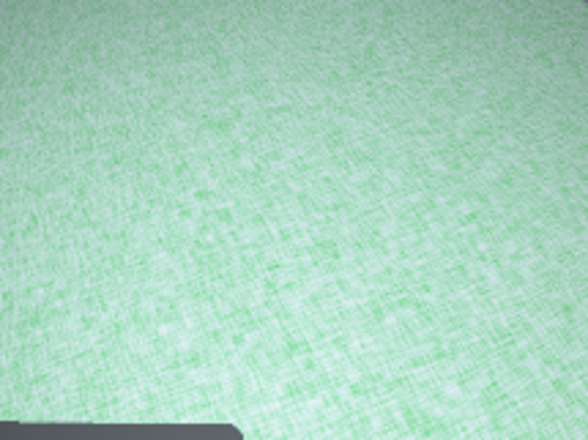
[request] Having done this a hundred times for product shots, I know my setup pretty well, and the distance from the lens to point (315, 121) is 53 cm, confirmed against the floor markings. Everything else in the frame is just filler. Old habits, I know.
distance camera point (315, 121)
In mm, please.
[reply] 530 mm
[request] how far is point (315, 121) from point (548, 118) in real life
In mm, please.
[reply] ~230 mm
